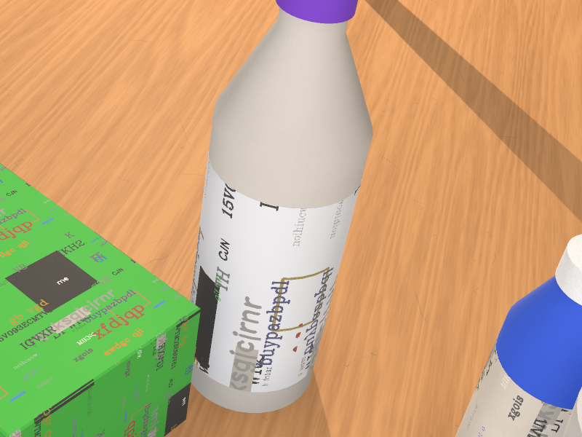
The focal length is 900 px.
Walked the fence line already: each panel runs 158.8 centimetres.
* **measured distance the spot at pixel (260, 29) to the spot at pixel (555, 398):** 47.2 centimetres
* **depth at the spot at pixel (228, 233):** 36.6 centimetres
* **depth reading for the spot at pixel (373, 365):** 46.2 centimetres
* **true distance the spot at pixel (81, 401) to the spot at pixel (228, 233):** 8.7 centimetres
